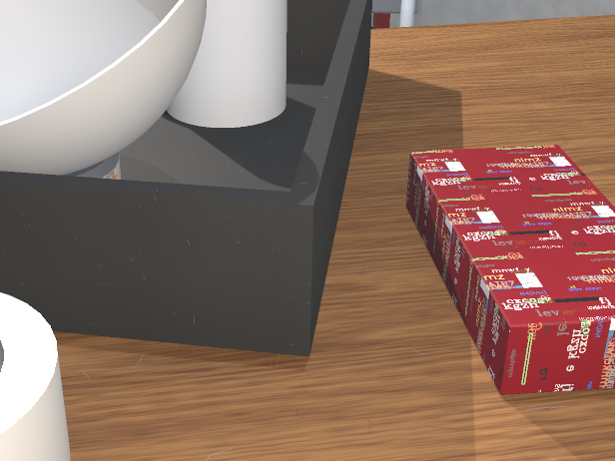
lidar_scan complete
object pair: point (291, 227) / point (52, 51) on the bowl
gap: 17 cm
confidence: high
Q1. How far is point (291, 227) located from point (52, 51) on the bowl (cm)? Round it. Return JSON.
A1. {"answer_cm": 17}

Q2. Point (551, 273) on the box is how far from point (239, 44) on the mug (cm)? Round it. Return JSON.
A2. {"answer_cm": 20}

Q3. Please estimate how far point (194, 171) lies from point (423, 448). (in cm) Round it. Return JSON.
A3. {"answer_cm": 19}

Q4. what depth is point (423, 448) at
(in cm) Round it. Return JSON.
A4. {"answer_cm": 27}

